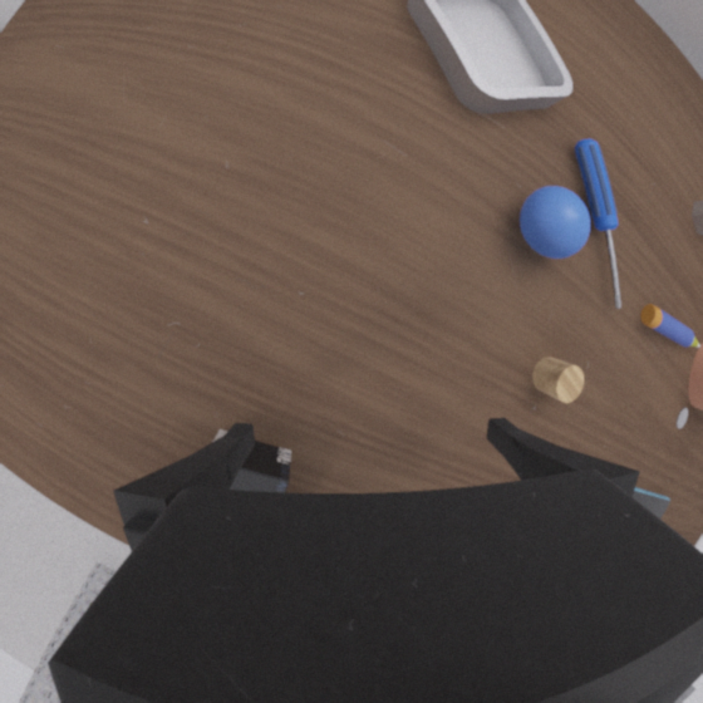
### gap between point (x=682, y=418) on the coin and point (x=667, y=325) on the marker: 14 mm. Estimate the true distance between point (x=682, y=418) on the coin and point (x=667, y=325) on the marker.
14 mm can't be right. It looks like about 14 cm.

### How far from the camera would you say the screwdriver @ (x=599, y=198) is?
18 cm.

